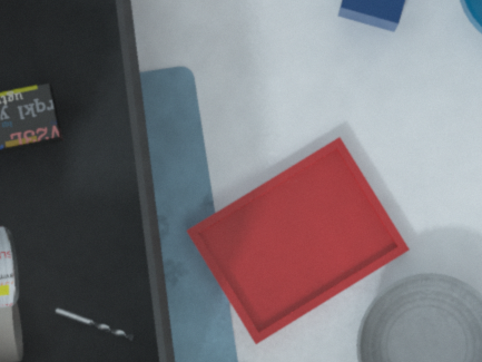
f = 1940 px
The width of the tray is 16cm.
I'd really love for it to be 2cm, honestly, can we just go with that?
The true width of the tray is 16cm.
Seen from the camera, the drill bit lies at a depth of 174cm.
